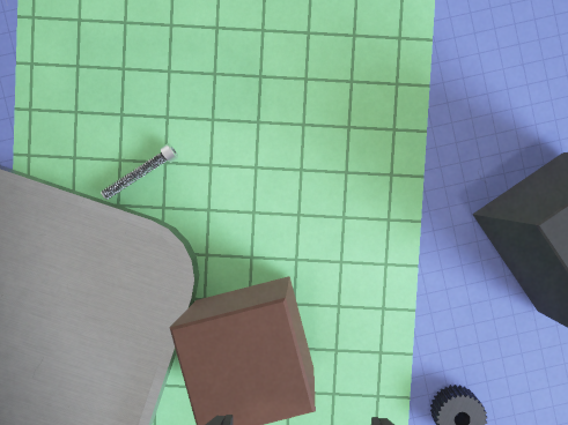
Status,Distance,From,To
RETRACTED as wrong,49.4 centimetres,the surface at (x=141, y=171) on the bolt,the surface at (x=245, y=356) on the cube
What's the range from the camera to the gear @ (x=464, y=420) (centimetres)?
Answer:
Around 25.2 centimetres.
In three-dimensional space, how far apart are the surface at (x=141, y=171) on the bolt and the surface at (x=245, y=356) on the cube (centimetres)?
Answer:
Approximately 11.2 centimetres.
